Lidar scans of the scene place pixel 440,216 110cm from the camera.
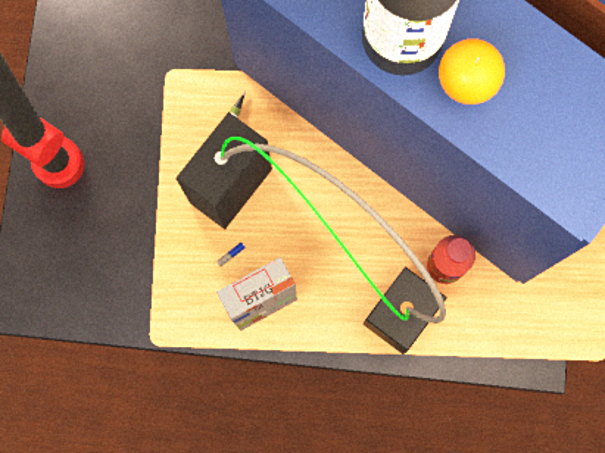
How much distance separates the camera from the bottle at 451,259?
101.8cm
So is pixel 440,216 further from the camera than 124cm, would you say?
No
